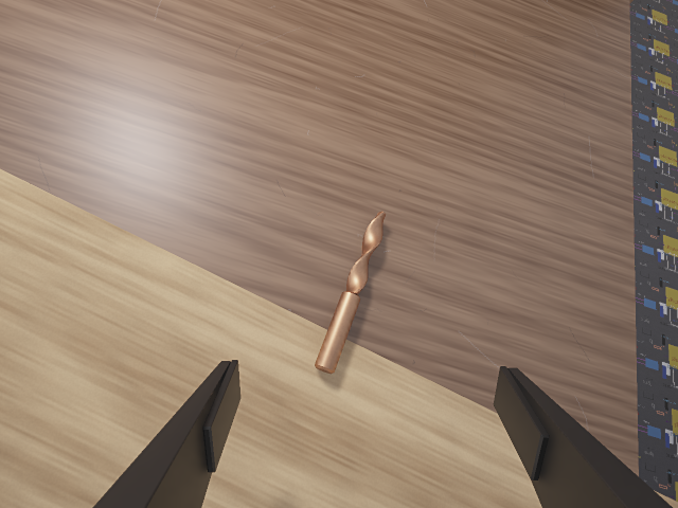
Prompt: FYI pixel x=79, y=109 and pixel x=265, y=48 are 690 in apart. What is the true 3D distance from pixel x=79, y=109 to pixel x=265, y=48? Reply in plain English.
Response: About 3.9 in, going by the photo. Is 690 in a typo?

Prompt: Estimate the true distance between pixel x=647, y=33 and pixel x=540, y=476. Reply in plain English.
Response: Approximately 95.1 in.

